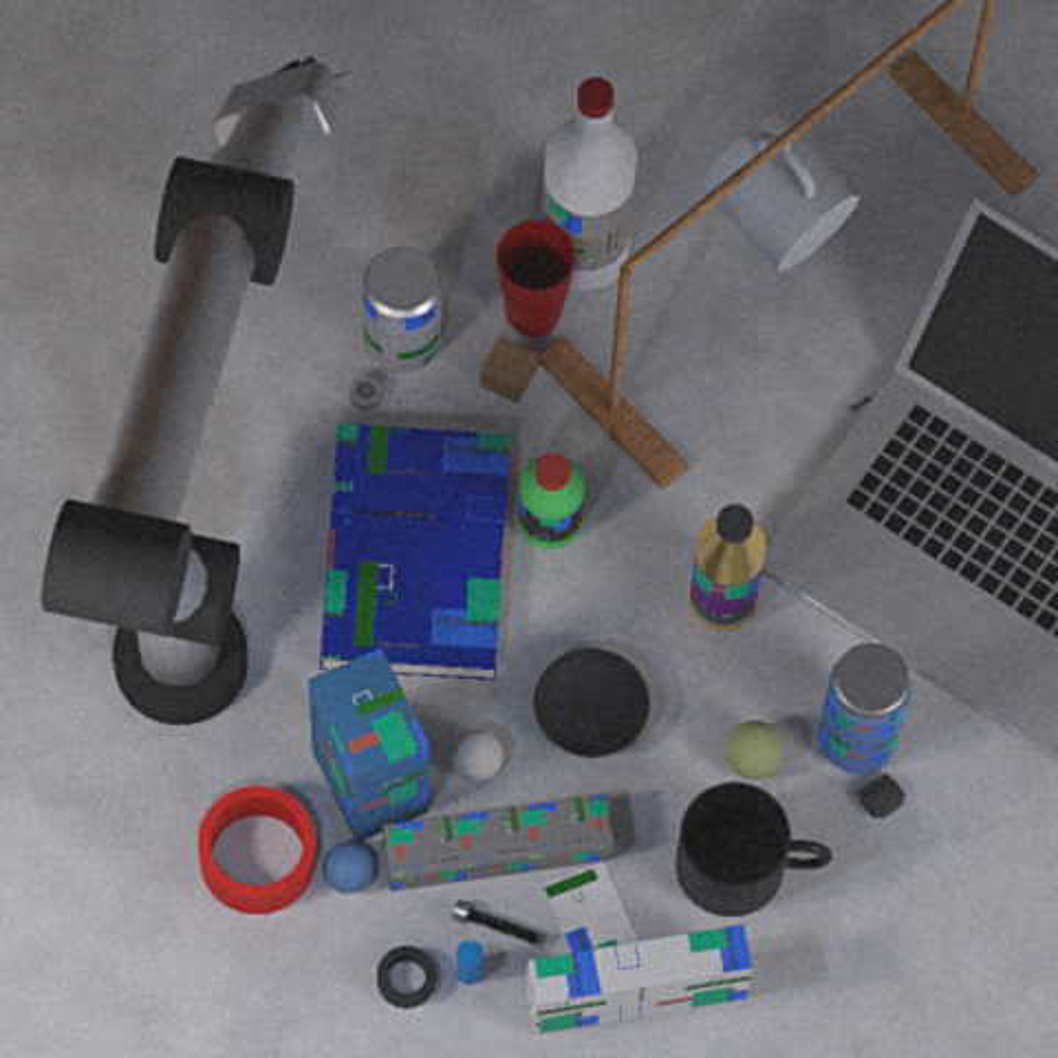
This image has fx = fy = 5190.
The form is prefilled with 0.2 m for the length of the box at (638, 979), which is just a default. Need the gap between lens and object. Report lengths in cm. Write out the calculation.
Physical size ≈ 18.1 cm
Opposite edges: (528, 998), (749, 960)
Size in pixels = √((749 - 528)² + (998 - 960)²) = 224 px
Distance = focal length · physical size / size in pixels = 5190 · 18.1 / 224 = 419.4 cm
